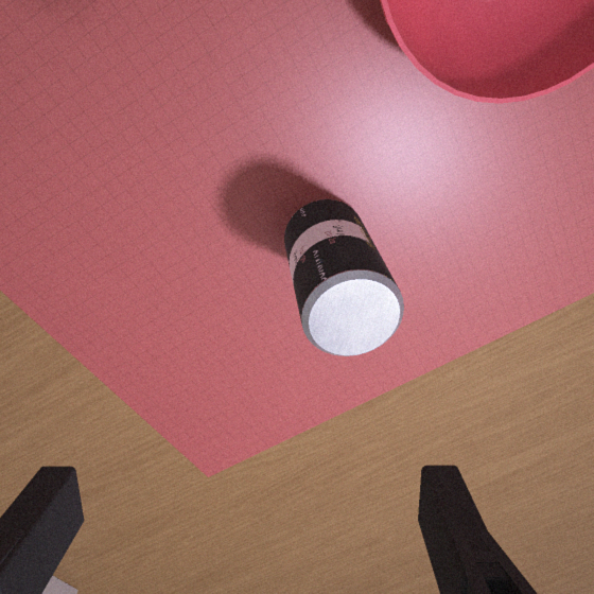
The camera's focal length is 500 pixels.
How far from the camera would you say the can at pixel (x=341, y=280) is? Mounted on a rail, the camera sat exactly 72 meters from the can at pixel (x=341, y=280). Roughly 0.299 meters. The 72 meters figure must have the wrong number or unit.
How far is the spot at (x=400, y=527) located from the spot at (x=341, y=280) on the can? 1.772 meters or so.
